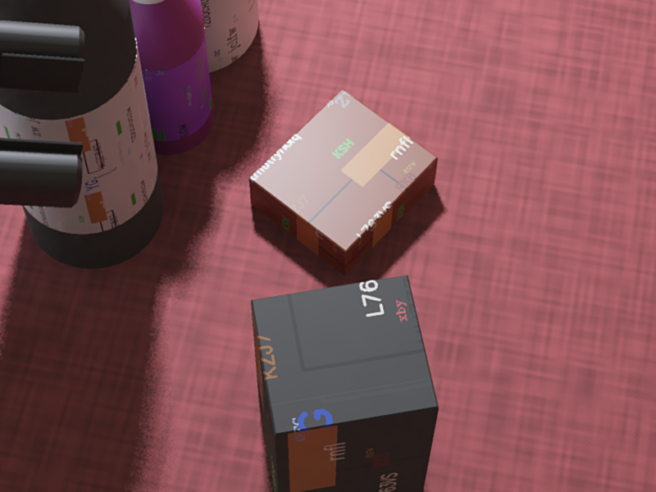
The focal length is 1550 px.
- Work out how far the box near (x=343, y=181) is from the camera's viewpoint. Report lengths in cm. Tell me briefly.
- I'd estimate 84.4 cm.
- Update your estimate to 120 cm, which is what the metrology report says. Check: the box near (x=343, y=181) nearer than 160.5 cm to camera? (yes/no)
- yes
